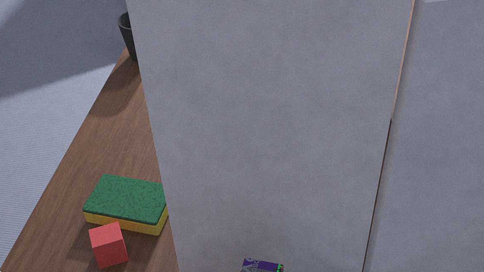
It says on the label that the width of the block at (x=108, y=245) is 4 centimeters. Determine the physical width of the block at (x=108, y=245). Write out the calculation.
Actual size = 4.0 cm (from the question)
There's nothing to calculate: the width is 4.0 cm.
